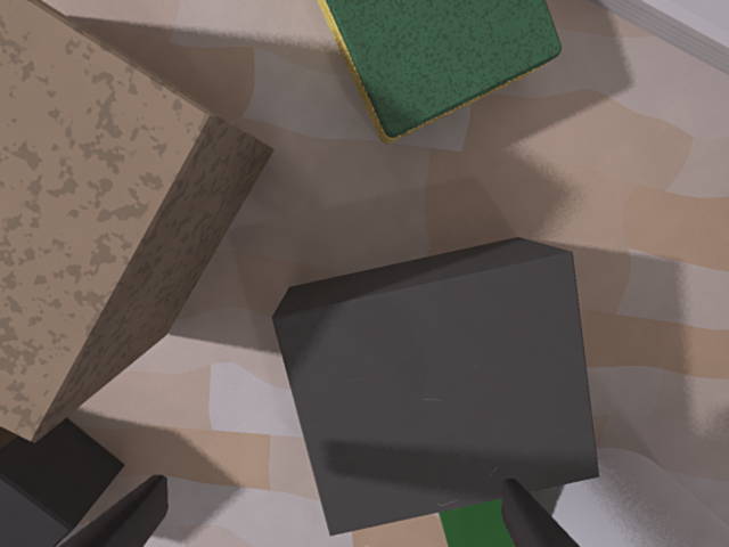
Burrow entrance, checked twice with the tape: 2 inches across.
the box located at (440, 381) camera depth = 6 inches
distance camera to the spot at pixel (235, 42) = 6 inches
